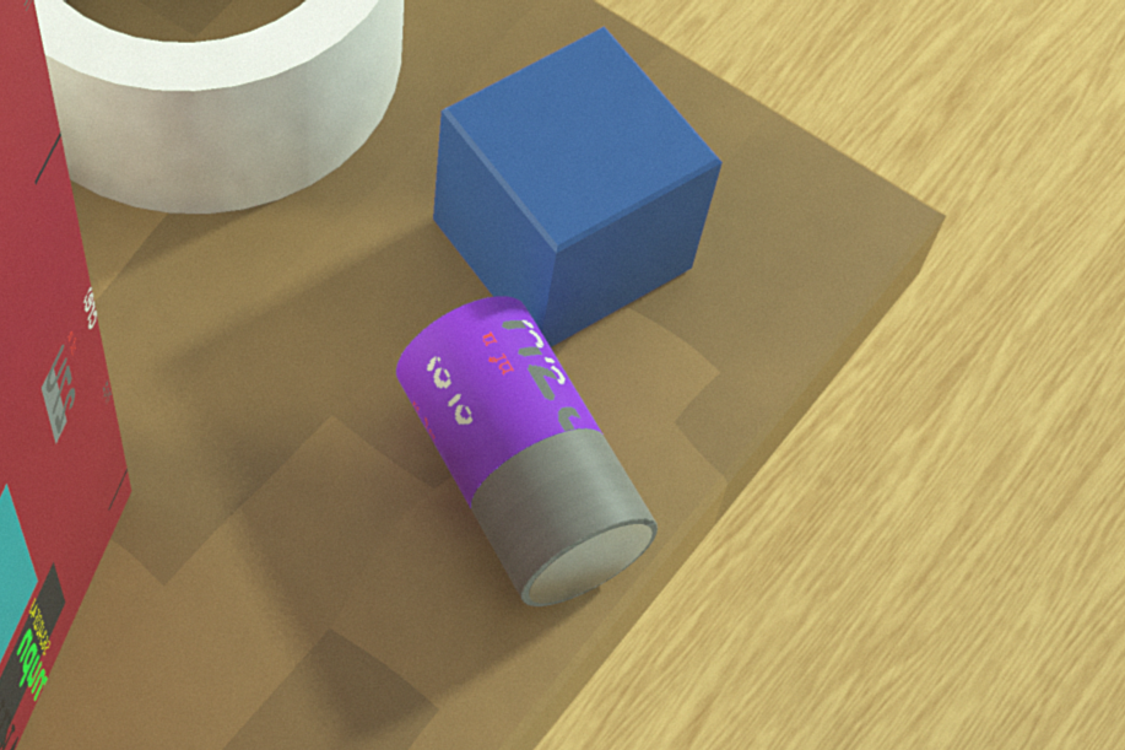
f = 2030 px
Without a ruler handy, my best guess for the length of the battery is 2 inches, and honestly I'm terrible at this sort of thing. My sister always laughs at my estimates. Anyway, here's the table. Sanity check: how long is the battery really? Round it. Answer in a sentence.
I make the battery about 3 inches.
